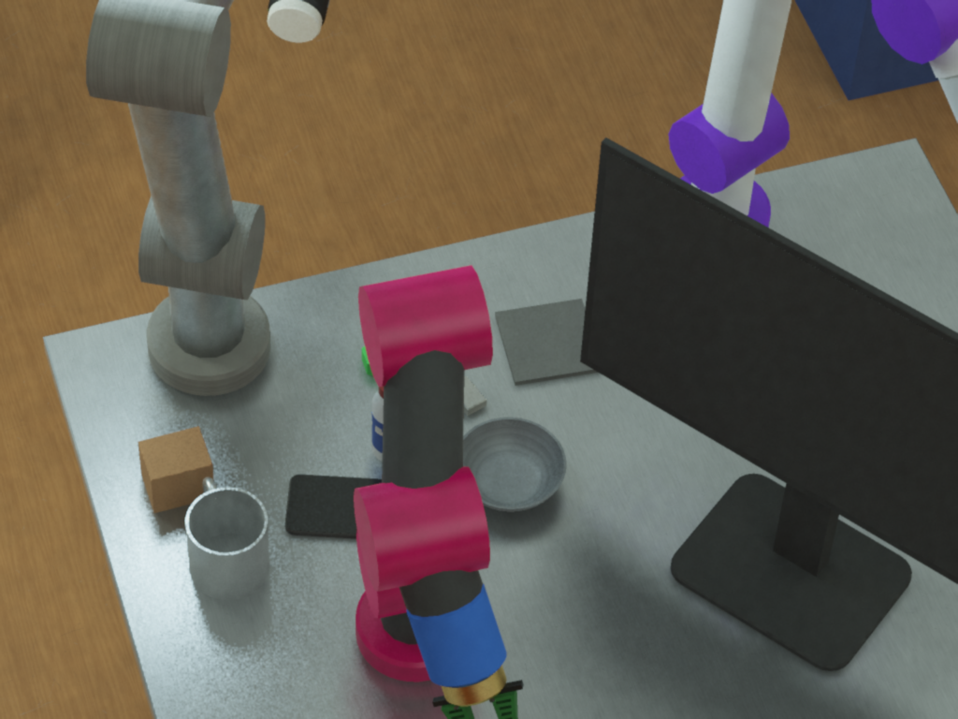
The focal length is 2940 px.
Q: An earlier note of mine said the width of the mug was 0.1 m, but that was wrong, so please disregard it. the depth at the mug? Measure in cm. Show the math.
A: Real size ≈ 8.3 cm
Opposite edges: (187, 539), (267, 536)
Size in the image = √((267 - 187)² + (539 - 536)²) = 80 px
Distance from the camera = focal length · real size / size in the image = 2940 · 8.3 / 80 = 305.0 cm
